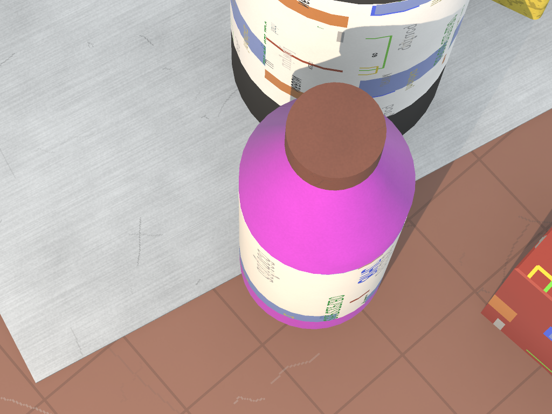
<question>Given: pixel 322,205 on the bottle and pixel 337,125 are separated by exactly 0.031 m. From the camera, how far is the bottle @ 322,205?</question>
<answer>about 0.467 m</answer>
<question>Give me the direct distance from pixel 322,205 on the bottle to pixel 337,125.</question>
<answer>0.031 m</answer>
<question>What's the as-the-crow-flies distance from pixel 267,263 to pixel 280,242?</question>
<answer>about 0.034 m</answer>
